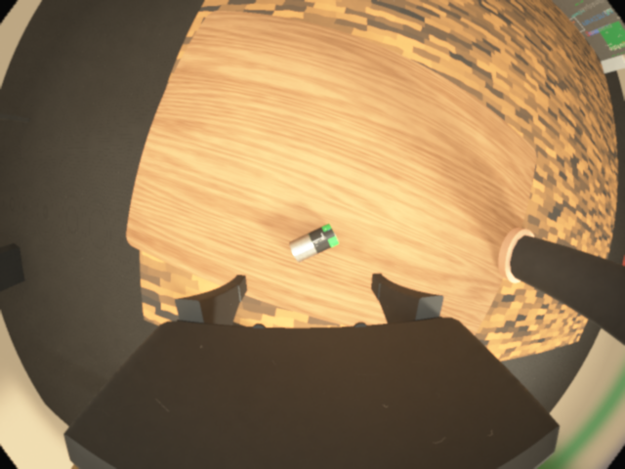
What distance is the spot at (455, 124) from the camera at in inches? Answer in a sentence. The camera sees the spot at (455, 124) at a depth of 9.9 inches.
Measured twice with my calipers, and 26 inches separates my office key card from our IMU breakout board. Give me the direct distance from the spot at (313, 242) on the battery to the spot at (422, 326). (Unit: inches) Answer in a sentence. Taking depth into account, the spot at (313, 242) on the battery and the spot at (422, 326) are 7.4 inches apart.
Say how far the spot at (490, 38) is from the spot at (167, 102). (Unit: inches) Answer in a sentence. As the crow flies, the spot at (490, 38) to the spot at (167, 102) is 21.1 inches.
